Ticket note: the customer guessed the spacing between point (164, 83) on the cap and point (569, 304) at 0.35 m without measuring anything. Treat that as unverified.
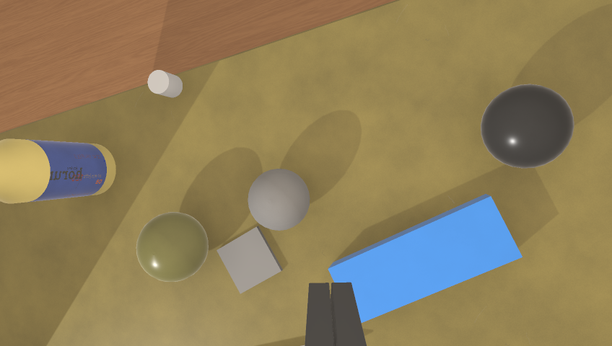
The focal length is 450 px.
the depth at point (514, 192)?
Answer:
0.393 m
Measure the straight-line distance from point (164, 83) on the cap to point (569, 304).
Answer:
0.418 m
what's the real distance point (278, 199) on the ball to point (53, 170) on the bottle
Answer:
0.204 m
